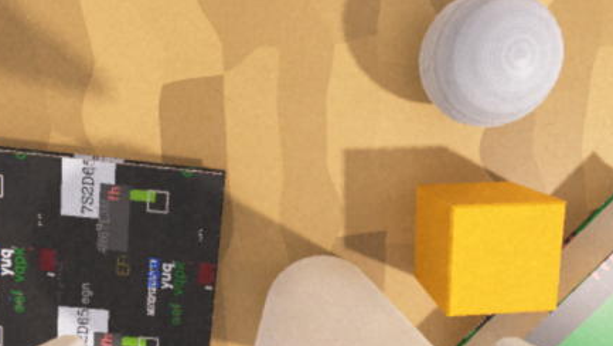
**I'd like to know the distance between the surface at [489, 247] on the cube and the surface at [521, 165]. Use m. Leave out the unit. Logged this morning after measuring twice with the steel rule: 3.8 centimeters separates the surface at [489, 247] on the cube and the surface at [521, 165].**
0.038

